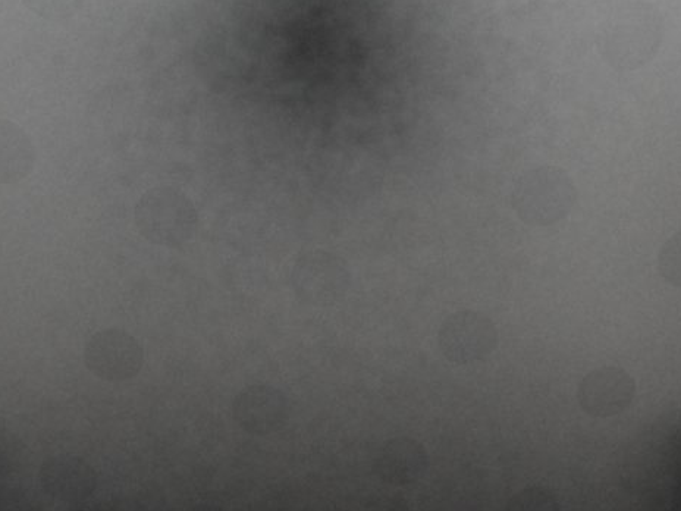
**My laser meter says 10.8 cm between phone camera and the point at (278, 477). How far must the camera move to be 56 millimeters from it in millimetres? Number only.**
52

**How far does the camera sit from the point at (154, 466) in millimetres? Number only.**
107

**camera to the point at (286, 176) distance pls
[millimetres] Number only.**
95

